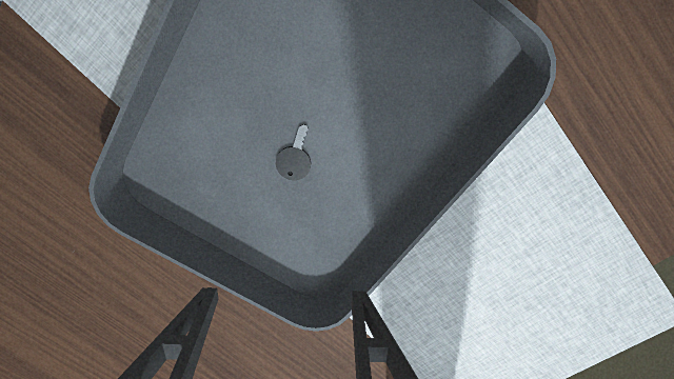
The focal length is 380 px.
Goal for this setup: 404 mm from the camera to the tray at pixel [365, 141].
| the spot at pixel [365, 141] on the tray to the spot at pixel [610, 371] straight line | 1469 mm |
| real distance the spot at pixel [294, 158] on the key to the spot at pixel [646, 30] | 260 mm |
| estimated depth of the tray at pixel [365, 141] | 289 mm |
